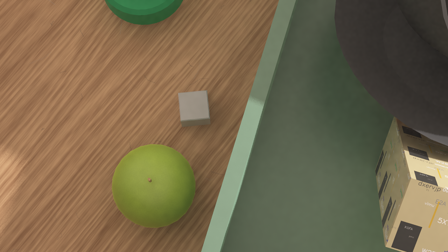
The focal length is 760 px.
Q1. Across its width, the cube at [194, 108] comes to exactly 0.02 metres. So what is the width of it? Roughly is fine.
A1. 0.02 metres

